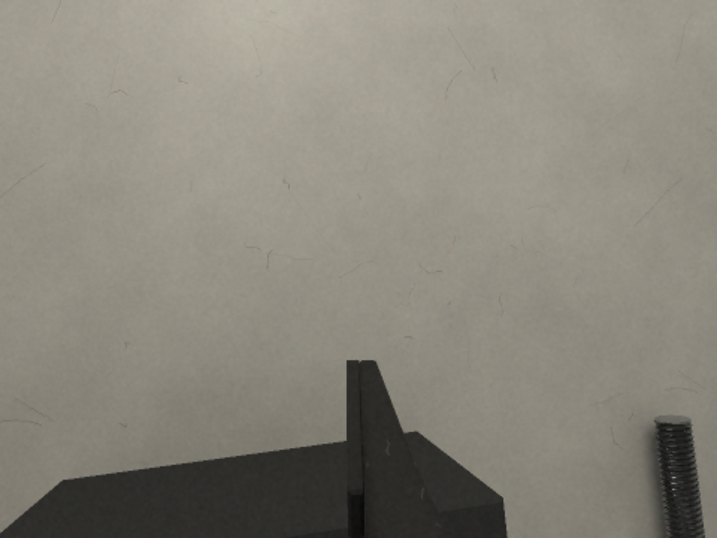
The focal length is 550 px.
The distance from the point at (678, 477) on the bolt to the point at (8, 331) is 0.299 m.
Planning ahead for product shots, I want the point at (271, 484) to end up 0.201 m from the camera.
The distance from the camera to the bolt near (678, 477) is 0.252 m.
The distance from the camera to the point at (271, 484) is 0.191 m.
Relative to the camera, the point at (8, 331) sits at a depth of 0.223 m.
